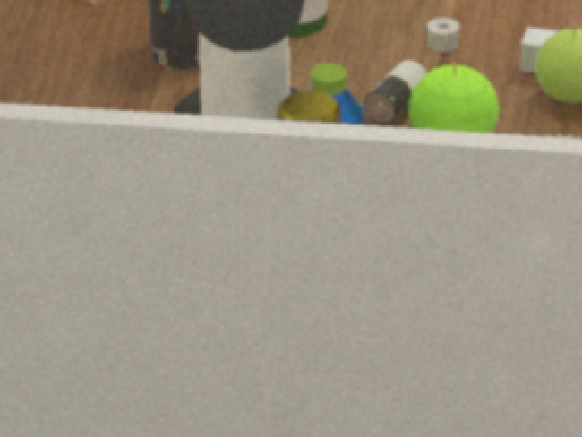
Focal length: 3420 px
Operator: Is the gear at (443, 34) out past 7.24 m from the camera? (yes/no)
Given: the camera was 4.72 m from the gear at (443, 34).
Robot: no
